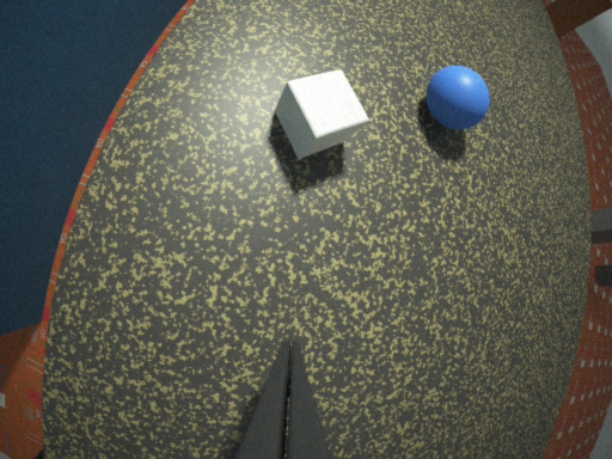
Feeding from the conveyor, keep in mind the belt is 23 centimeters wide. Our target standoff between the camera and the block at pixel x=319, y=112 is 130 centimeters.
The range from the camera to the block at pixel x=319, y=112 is 19 centimeters.
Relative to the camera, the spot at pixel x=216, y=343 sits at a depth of 20 centimeters.
